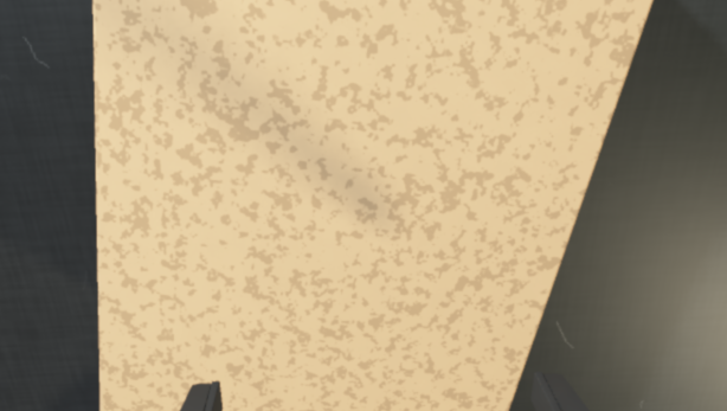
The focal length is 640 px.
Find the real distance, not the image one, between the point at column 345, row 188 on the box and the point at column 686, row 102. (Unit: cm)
16.2

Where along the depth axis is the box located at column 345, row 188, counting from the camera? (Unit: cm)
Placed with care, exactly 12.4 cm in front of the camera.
12.4

